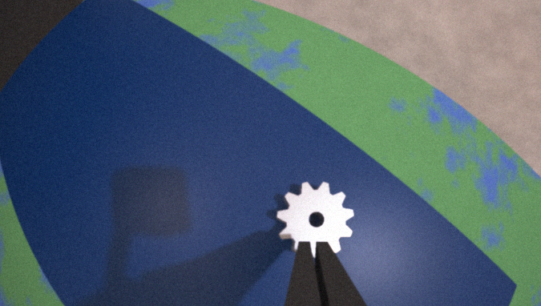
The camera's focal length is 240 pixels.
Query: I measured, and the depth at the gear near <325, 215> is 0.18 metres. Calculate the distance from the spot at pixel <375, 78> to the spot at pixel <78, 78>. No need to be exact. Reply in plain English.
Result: It comes to 0.39 metres.
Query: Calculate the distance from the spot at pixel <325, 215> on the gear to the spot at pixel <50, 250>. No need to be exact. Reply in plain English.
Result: I get 0.3 metres.
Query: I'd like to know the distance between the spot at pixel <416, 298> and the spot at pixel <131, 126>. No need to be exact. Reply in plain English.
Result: Straight line: 0.34 metres.
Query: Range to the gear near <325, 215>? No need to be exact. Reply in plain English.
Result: The answer is 0.18 metres.
